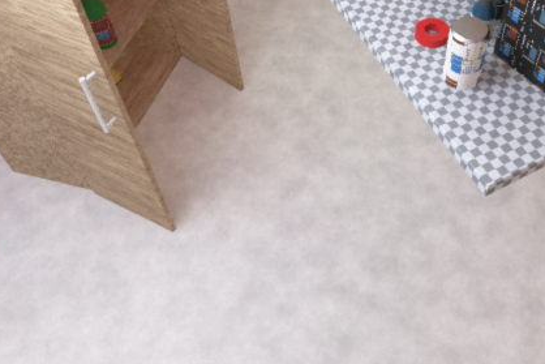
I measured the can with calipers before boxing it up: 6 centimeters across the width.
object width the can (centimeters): 6
